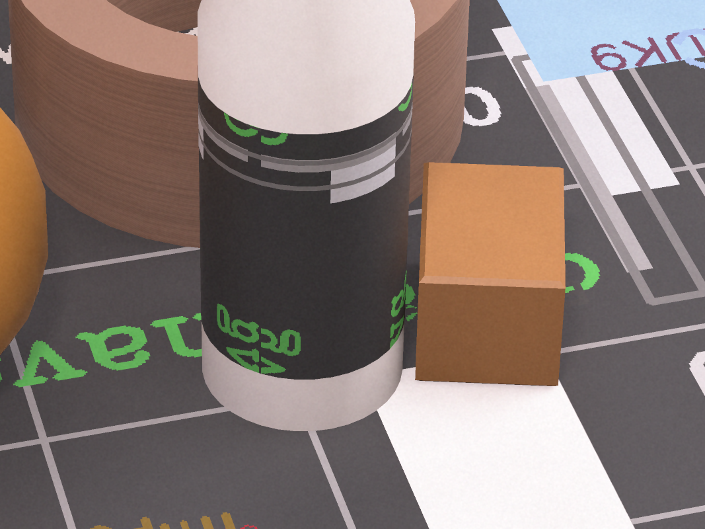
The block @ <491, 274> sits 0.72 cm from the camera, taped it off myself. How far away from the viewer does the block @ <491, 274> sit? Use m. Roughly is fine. 0.72 cm can't be right. It looks like about 0.72 m.
